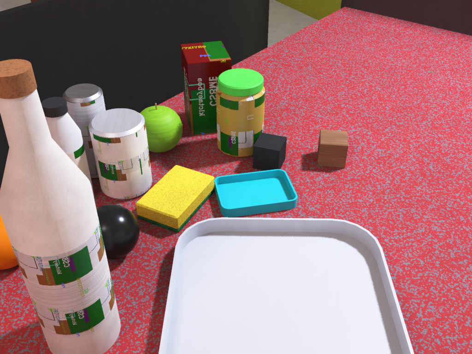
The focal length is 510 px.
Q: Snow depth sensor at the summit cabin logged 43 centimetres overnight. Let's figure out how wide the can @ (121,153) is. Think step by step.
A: Depth ≈ 68.9 cm
Edges: (95, 159), (148, 148)
Size in pixels = √((148 − 95)² + (159 − 148)²) = 54 px
True size = depth × size in pixels / focal length = 68.9 × 54 / 510 = 7.3 cm
